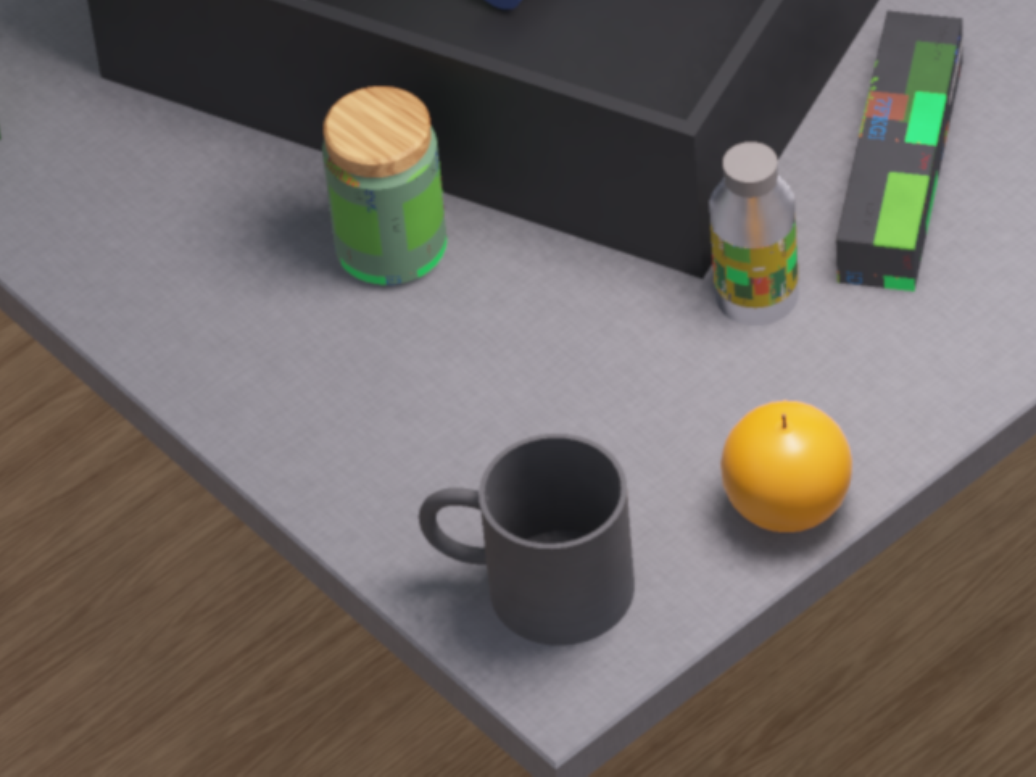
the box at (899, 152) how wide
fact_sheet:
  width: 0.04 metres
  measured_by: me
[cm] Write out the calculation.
Physical span = 4.0 cm (from the question)
So the width is 4.0 cm.
